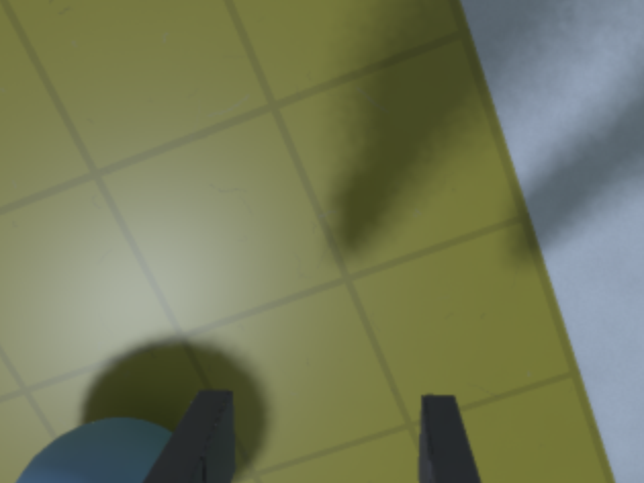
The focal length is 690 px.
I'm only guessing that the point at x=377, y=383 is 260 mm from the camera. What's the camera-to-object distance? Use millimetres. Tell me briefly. 219 mm or so.
